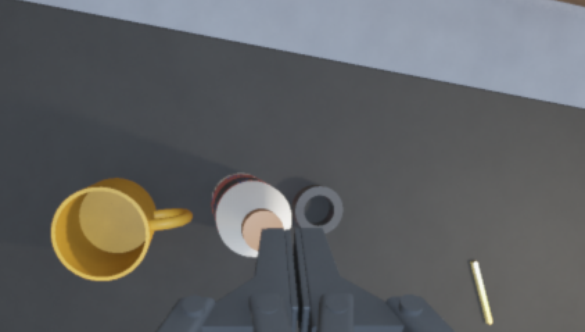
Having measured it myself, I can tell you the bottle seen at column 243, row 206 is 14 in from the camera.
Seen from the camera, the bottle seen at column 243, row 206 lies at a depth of 14 in.
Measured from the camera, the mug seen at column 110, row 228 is 17.9 in away.
